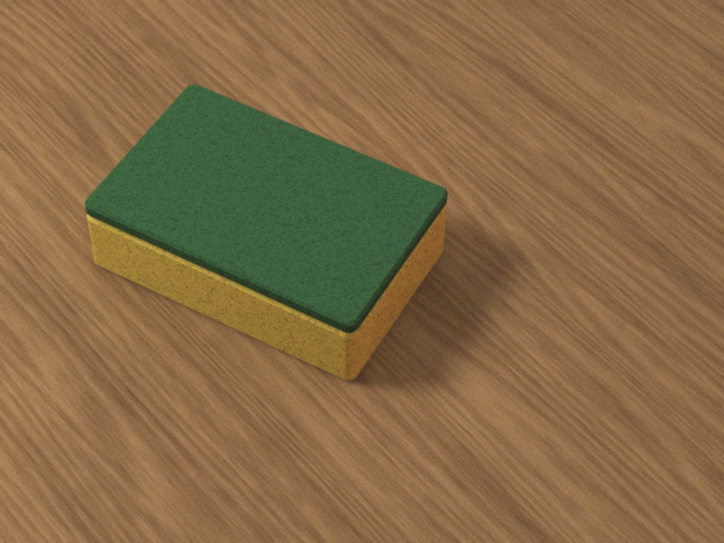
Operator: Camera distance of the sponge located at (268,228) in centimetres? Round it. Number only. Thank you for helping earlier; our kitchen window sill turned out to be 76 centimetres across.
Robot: 59
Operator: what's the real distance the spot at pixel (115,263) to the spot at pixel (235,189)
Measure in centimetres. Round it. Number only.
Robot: 5
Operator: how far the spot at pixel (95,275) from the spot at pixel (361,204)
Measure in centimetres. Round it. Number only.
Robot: 11
